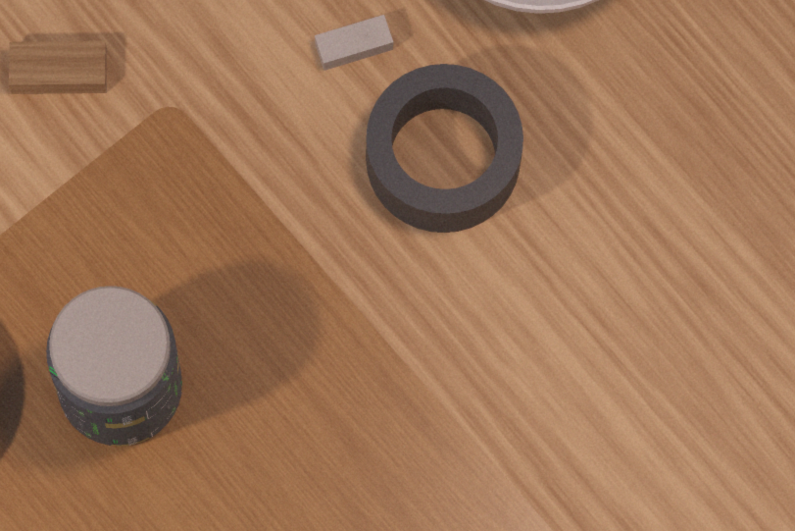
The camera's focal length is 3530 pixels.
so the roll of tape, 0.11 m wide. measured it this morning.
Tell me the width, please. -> 0.11 m
